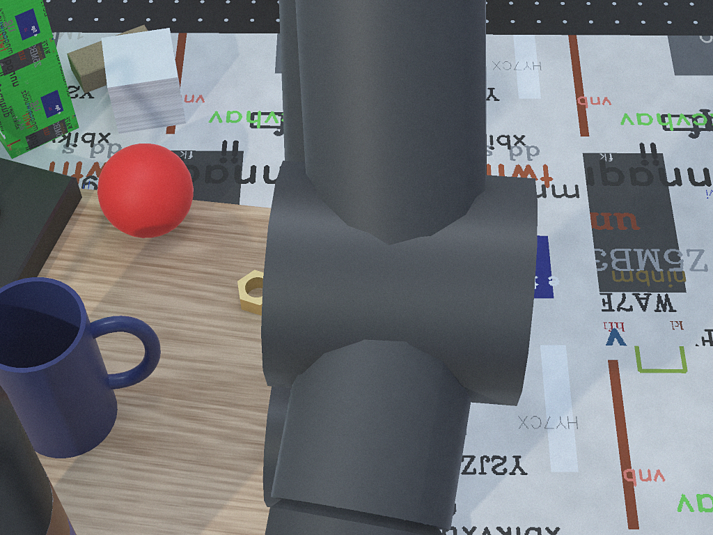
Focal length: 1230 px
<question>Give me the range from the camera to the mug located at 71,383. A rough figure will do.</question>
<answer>28 inches</answer>
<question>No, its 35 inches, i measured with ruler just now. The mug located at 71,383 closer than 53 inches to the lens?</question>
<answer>yes</answer>
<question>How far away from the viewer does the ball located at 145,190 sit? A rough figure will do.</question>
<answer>40 inches</answer>
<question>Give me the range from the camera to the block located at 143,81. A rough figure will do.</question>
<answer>44 inches</answer>
